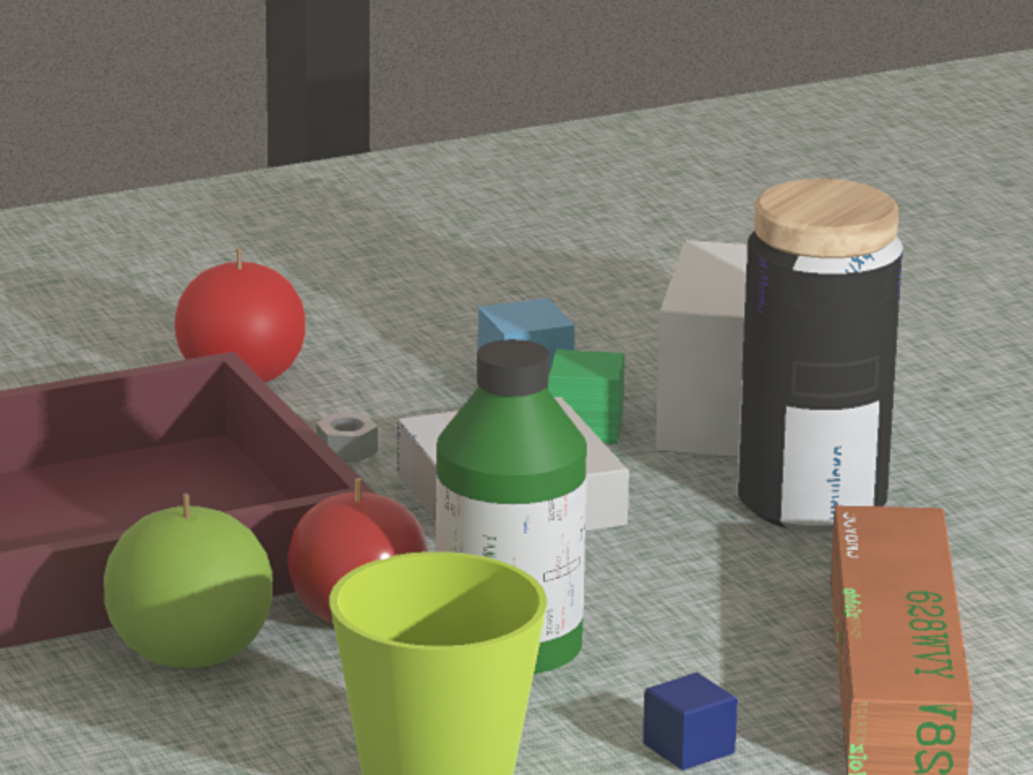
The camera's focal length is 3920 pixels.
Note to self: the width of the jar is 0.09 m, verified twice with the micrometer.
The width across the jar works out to 0.09 m.
